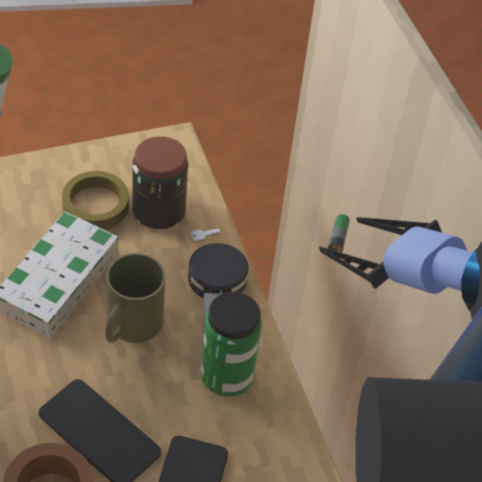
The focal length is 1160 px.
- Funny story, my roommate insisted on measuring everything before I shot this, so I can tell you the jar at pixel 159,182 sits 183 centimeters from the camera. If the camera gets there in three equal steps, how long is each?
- 61 centimeters
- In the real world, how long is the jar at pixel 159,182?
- 15 centimeters
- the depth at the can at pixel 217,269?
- 182 centimeters
